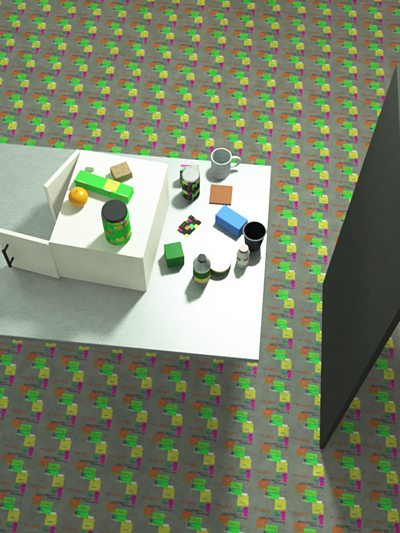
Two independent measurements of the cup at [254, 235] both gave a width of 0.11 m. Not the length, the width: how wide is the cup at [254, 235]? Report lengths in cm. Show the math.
Physical span = 11.0 cm (from the question)
So the width is 11.0 cm.
